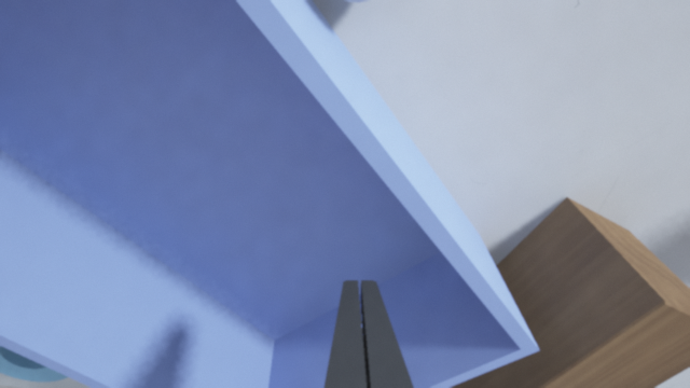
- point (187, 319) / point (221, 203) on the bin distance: 7.8 cm.
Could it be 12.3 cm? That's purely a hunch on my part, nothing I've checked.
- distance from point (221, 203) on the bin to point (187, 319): 7.8 cm.
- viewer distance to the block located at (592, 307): 18.9 cm.
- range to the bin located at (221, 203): 21.8 cm.
